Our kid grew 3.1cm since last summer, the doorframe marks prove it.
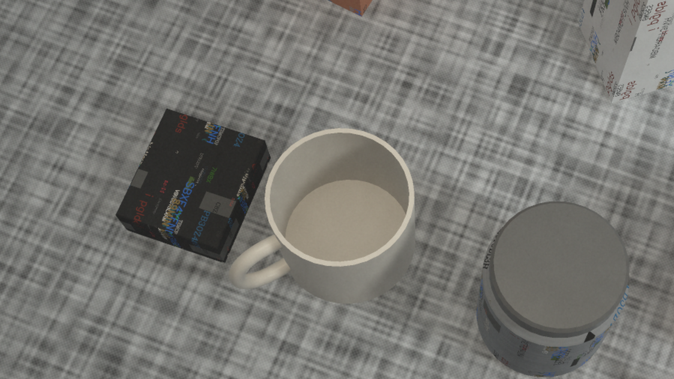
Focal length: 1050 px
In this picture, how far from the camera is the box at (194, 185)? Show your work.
Actual size ≈ 7.6 cm
Endpoints: (141, 161), (248, 208)
Size in the image = √((248 − 141)² + (208 − 161)²) = 117 px
Distance = focal length × actual size / size in the image = 1050 × 7.6 / 117 = 68.2 cm
